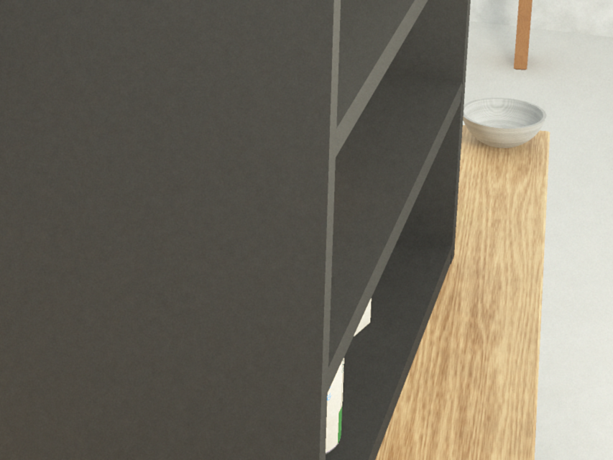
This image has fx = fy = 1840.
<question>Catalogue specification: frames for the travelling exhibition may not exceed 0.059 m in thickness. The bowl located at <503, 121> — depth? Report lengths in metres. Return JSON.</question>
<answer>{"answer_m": 1.845}</answer>
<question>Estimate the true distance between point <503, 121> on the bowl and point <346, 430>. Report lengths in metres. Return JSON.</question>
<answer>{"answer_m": 0.637}</answer>
